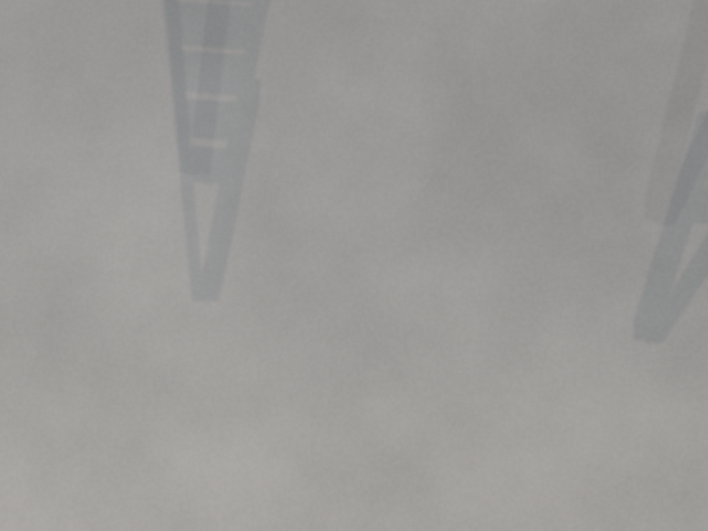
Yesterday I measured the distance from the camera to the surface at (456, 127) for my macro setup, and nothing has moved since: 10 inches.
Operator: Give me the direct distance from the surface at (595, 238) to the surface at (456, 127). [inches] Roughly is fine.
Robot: Straight line: 2 inches.
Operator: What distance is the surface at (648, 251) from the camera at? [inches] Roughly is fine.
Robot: The camera is 10 inches from the surface at (648, 251).
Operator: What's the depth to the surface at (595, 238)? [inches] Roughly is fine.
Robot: The depth is 10 inches.
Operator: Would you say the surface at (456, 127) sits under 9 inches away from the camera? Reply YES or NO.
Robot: NO.
